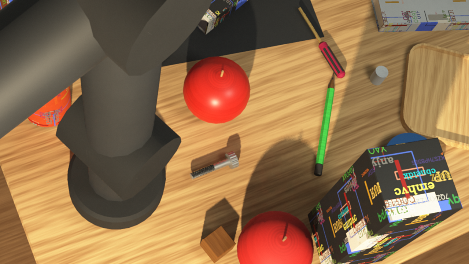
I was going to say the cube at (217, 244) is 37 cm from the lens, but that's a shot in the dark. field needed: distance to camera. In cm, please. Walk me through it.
Real span ≈ 3.0 cm
Edge pixels: (206, 252), (228, 235)
Span in the image = √((228 - 206)² + (252 - 235)²) = 28 px
Focal length ≈ 720 px
Depth = focal length · real span / span in the image = 720 · 3.0 / 28 = 77.1 cm
